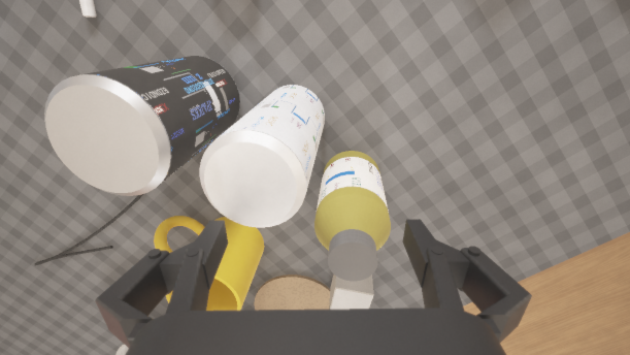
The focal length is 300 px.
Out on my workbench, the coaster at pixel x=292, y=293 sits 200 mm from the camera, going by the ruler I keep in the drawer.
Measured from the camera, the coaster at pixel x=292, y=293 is 200 mm away.
